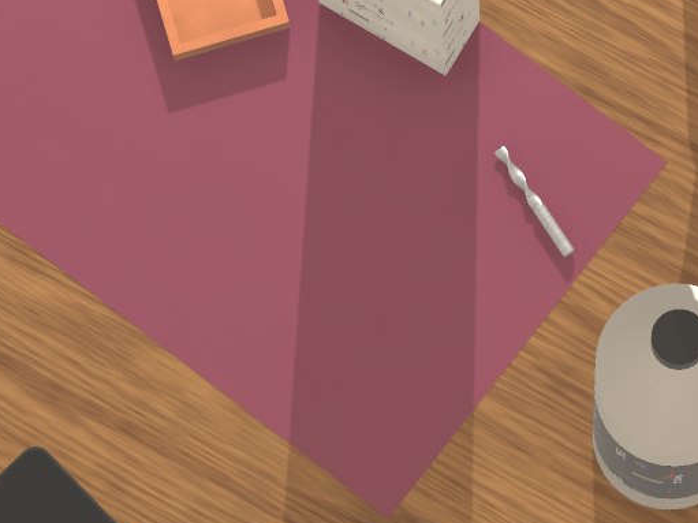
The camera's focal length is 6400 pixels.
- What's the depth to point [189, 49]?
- 3.73 m.
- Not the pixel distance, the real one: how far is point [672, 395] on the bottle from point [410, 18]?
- 0.33 m or so.
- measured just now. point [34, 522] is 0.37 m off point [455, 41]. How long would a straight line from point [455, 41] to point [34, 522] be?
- It comes to 0.37 m.
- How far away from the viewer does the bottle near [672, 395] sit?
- Depth: 3.44 m.
